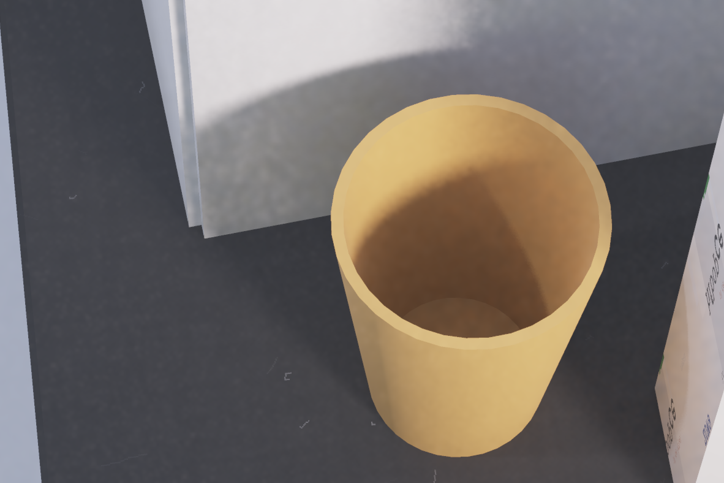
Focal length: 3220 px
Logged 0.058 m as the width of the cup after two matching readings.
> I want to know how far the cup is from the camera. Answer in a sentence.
Relative to the camera, the cup sits at a depth of 0.76 m.
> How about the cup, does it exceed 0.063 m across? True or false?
false
